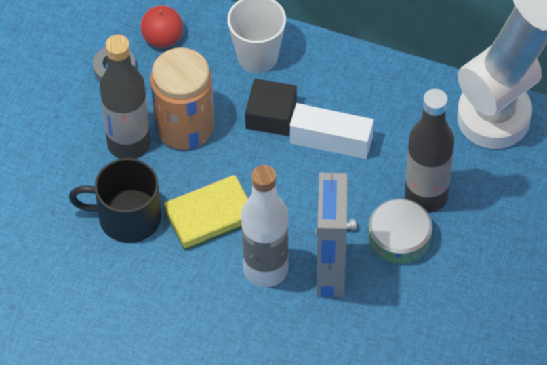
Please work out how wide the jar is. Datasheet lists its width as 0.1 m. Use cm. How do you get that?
Physical span = 10.0 cm (your figure)
So the width is 10.0 cm.
